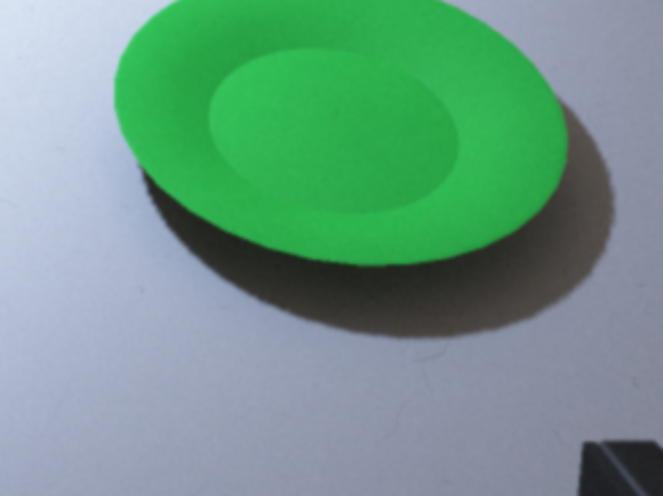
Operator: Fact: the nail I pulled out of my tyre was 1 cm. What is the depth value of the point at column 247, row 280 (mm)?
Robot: Approximately 407 millimeters
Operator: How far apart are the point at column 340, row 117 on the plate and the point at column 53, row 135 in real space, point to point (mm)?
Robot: Approximately 125 millimeters
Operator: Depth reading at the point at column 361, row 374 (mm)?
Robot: Approximately 386 millimeters
